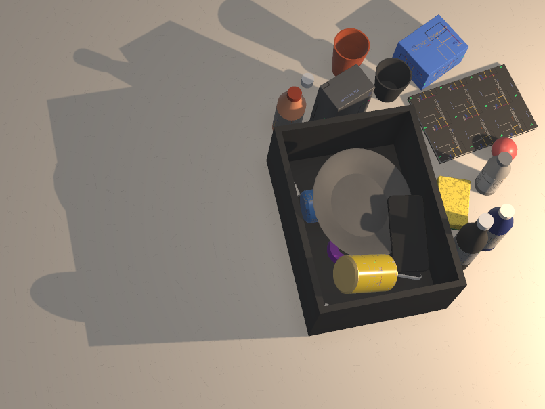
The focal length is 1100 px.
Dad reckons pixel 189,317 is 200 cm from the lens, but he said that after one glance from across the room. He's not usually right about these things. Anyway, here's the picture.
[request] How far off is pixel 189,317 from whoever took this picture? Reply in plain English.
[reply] 225 cm, roughly.
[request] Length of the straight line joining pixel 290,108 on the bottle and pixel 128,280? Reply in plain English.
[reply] Around 49 cm.
